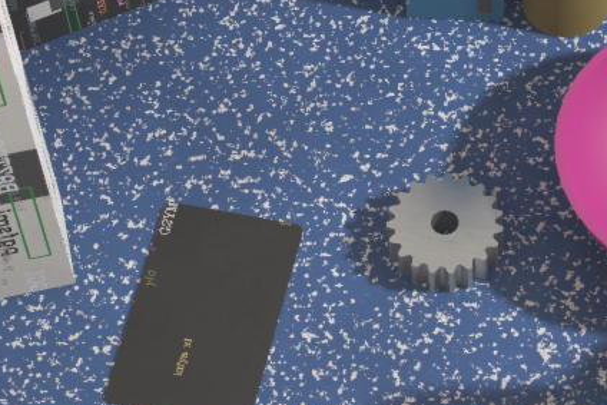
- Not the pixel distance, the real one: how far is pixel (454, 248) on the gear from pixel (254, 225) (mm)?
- 78 millimetres
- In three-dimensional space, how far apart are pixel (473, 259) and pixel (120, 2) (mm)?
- 183 millimetres
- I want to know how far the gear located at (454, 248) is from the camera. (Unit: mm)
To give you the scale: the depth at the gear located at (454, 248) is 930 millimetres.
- 930 millimetres
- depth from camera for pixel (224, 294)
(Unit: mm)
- 942 millimetres
